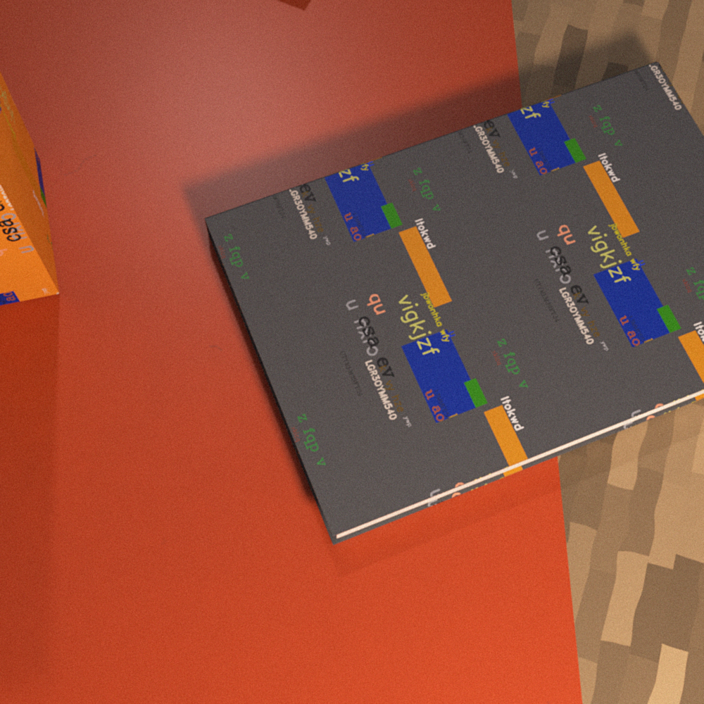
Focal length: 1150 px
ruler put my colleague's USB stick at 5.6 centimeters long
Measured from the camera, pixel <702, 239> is 43.1 centimeters away.
